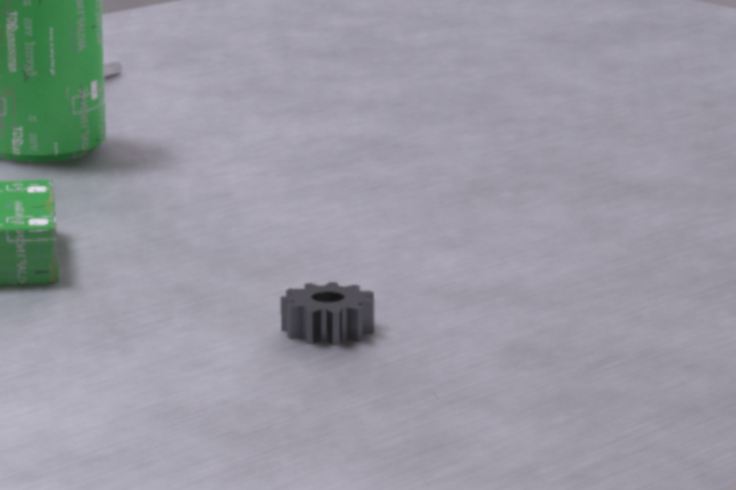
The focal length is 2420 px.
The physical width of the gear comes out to 4.3 centimeters.
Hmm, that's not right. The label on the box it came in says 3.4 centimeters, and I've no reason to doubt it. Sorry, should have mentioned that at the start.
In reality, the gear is 3.4 centimeters wide.
